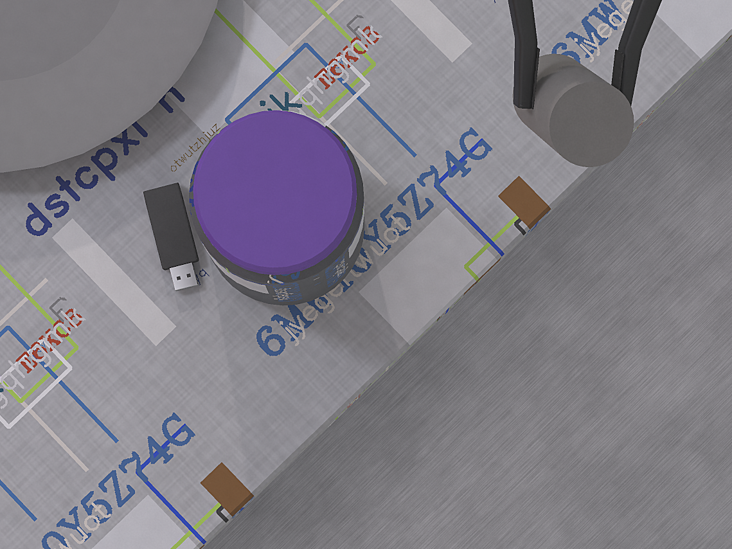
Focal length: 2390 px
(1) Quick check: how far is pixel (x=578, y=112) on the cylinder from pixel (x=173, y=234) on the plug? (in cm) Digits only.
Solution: 39
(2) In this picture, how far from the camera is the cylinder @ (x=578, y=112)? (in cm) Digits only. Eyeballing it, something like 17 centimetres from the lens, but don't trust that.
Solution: 86
